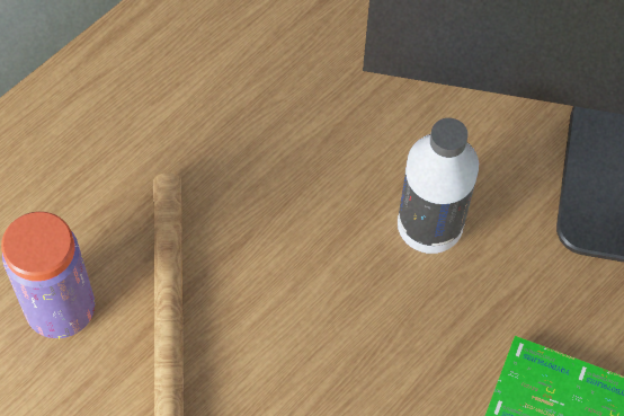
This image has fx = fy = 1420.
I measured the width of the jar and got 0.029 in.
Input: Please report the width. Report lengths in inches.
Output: 0.029 in can't be right. It looks like about 2.4 in.
